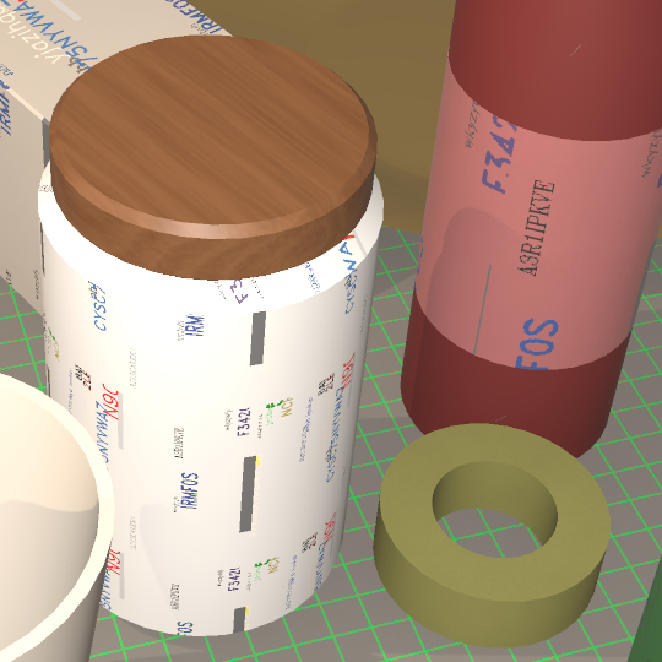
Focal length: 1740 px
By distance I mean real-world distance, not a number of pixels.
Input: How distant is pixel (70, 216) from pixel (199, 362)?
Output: 40 mm
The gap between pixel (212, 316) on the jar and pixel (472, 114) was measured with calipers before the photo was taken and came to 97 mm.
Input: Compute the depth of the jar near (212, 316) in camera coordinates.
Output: 353 mm
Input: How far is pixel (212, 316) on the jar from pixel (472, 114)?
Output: 97 mm
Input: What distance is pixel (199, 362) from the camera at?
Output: 362 mm
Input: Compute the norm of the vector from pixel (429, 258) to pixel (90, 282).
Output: 124 mm
